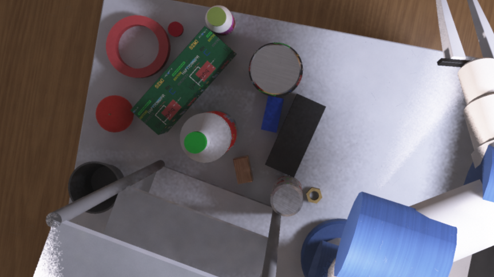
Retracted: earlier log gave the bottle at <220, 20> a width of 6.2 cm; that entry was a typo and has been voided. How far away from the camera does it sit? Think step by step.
Real span ≈ 4.2 cm
Edges: (211, 29), (229, 11)
Span in pixels = √((229 − 211)² + (29 − 11)²) = 25 px
Focal length ≈ 740 px
Depth = focal length × real span / span in pixels = 740 × 4.2 / 25 = 124.3 cm
